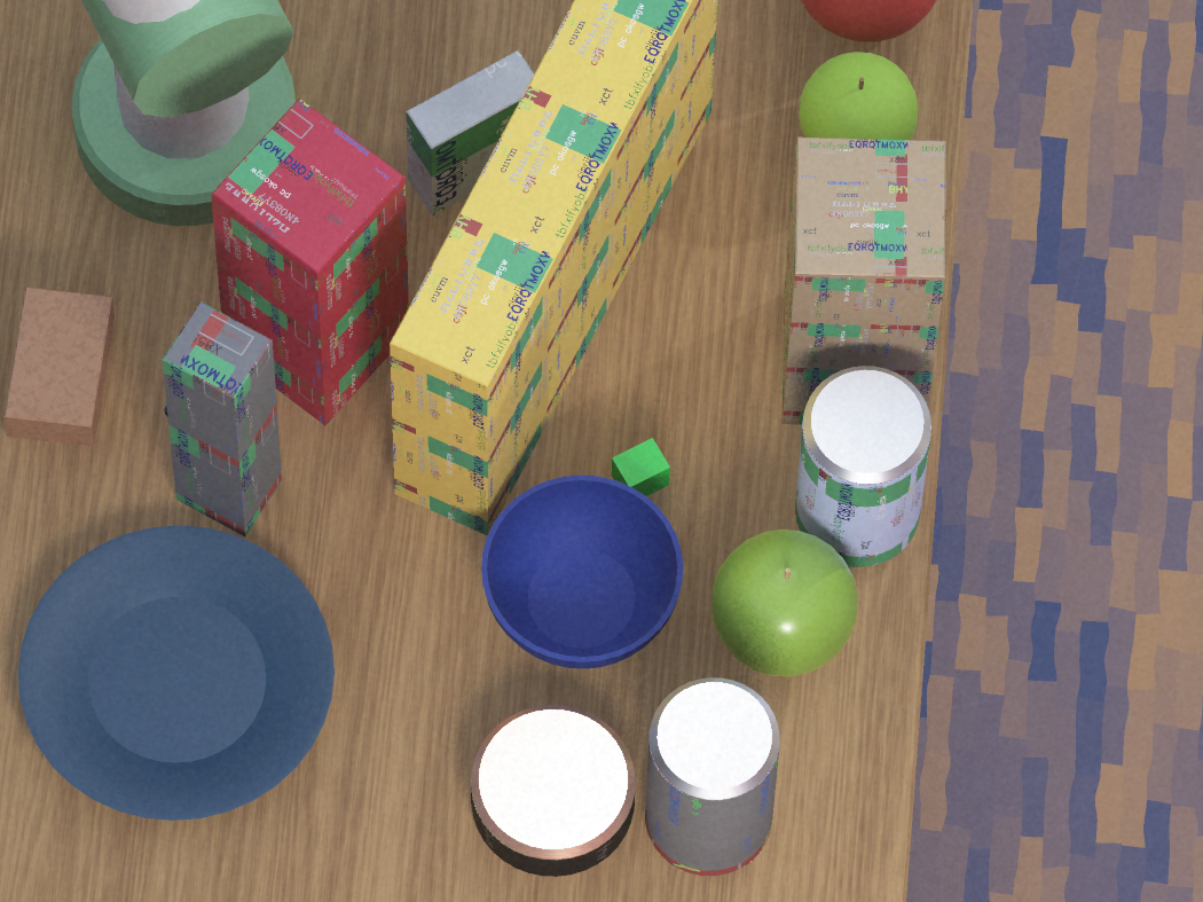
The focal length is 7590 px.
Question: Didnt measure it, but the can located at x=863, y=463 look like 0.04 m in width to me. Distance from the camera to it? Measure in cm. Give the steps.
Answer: Actual span ≈ 6.5 cm
Edges: (800, 459), (925, 474)
Span in the image = √((925 − 800)² + (474 − 459)²) = 126 px
Depth = focal length × actual span / span in the image = 7590 × 6.5 / 126 = 391.5 cm
